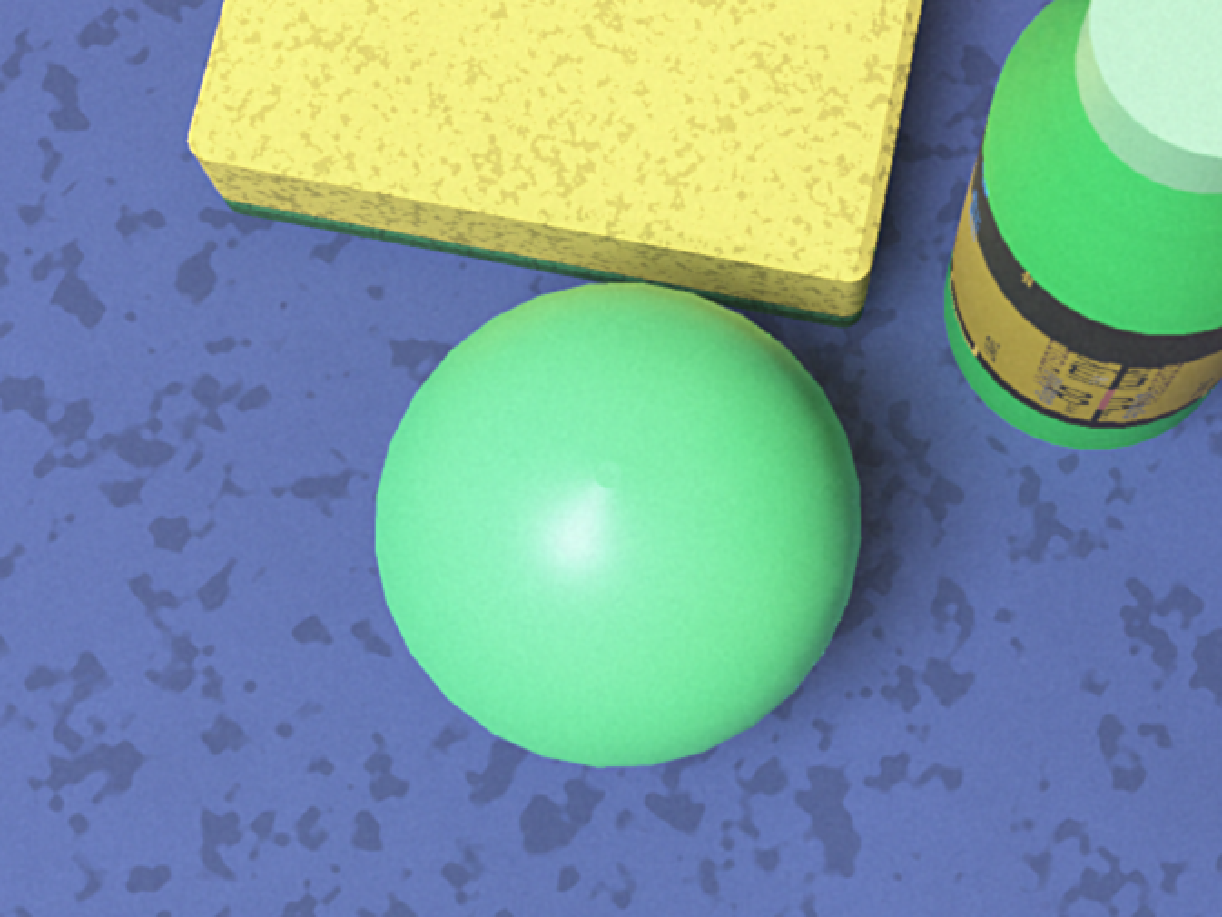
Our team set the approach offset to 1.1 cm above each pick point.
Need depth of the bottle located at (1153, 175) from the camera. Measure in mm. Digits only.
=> 290
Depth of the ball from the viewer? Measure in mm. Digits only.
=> 317
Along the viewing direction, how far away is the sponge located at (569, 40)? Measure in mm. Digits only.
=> 370
